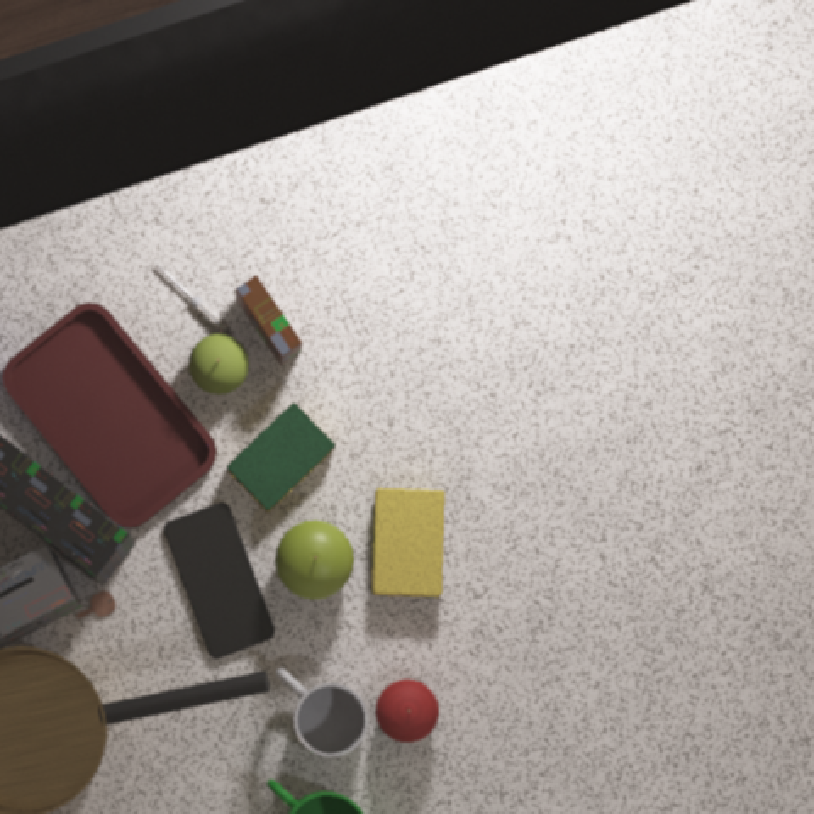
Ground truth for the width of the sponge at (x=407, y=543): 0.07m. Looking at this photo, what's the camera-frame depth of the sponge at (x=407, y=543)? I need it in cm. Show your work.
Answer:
Actual size = 7.0 cm (from the question)
Opposite edges: (373, 541), (442, 543)
Size in the image = sqrt((442 - 373)^2 + (543 - 541)^2) = 69 px
Focal length: about 3030 px
Depth = focal length * actual size / size in the image = 3030 * 7.0 / 69 = 307.4 cm
